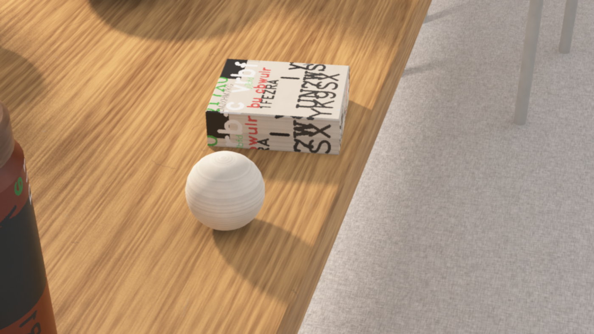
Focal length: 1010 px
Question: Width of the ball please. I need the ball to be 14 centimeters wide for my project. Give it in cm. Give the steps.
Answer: Distance from the camera ≈ 53.2 cm
Endpoints: (187, 203), (262, 178)
Size in the image = √((262 − 187)² + (203 − 178)²) = 79 px
True size = distance from the camera × size in the image ÷ focal length = 53.2 × 79 ÷ 1010 = 4.2 cm
